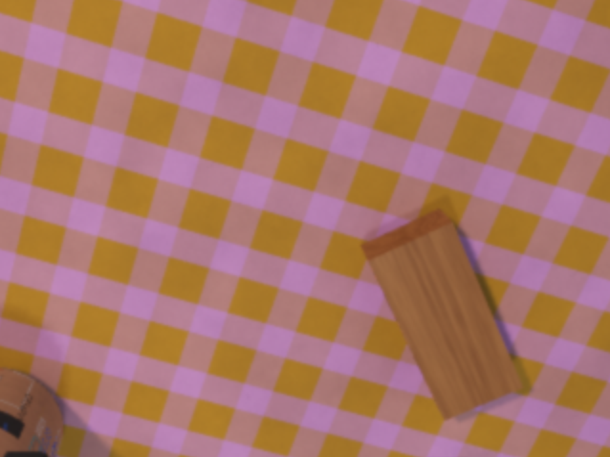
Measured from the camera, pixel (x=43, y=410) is 36 cm away.
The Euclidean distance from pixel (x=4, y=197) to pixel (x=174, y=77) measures 9.9 cm.
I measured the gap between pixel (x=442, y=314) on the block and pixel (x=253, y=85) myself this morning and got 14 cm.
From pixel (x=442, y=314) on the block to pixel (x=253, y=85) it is 14 cm.
